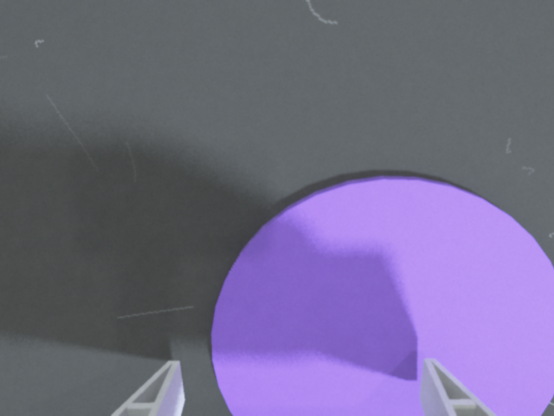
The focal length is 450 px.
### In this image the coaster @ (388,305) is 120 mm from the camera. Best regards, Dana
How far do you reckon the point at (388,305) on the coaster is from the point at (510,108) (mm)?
59 mm

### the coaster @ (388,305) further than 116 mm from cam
Yes

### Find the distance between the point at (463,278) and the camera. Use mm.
116 mm

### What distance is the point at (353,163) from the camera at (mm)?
115 mm

